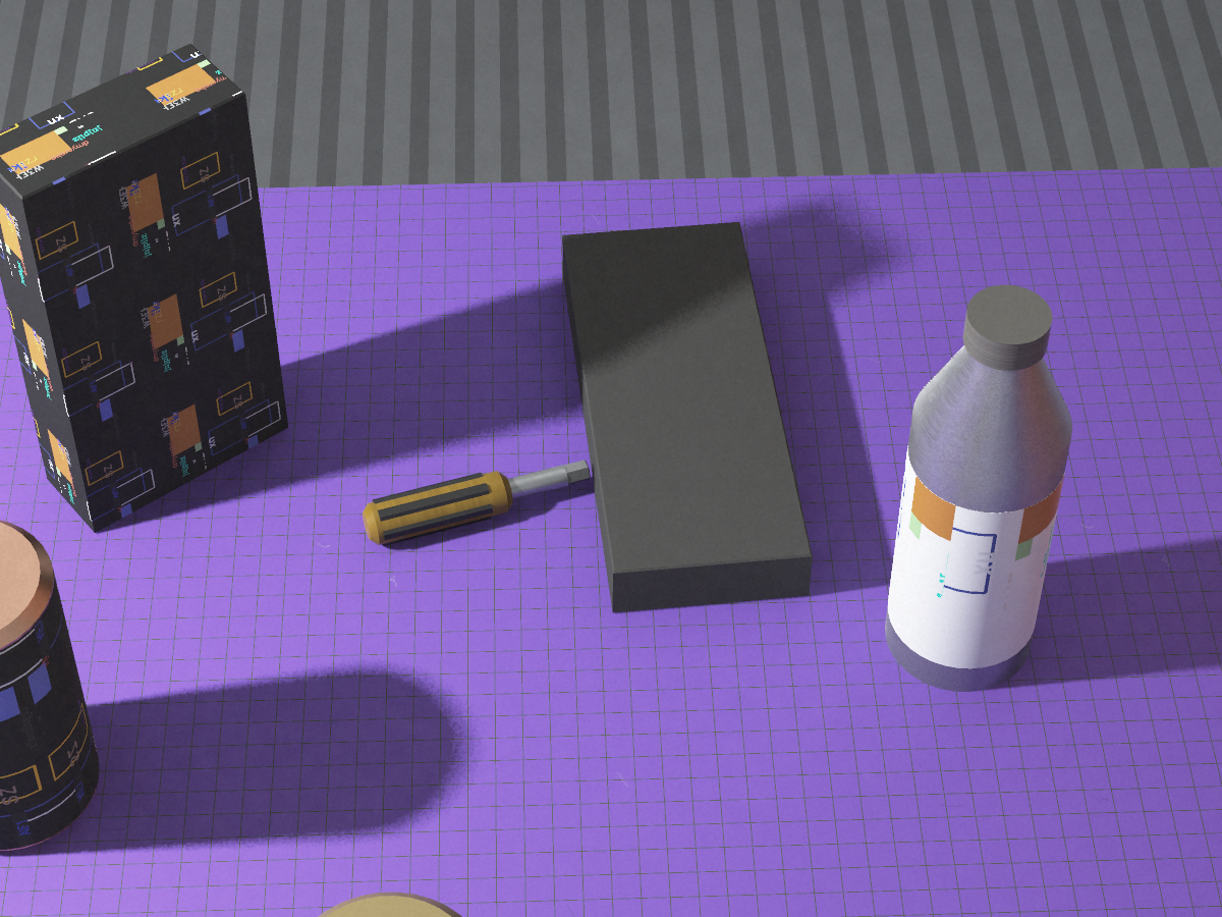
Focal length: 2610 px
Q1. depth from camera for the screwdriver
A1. roughly 107.4 centimetres

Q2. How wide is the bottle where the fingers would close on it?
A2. roughly 5.7 centimetres

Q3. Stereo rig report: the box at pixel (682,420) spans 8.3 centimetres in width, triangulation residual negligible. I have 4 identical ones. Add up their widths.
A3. 33.2 centimetres

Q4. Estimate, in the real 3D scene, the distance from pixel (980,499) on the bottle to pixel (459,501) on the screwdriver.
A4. roughly 23.6 centimetres

